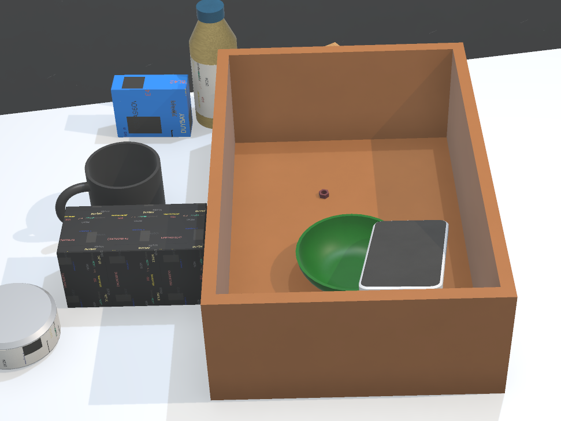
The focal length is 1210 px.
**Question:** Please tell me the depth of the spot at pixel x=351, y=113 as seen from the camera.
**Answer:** Measured from the camera, the spot at pixel x=351, y=113 is 132.3 cm away.

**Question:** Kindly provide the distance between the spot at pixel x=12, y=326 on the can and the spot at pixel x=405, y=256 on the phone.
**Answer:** The direct distance between the spot at pixel x=12, y=326 on the can and the spot at pixel x=405, y=256 on the phone works out to 36.4 cm.

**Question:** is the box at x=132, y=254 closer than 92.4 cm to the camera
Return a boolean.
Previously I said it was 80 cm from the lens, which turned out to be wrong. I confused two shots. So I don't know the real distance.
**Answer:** false

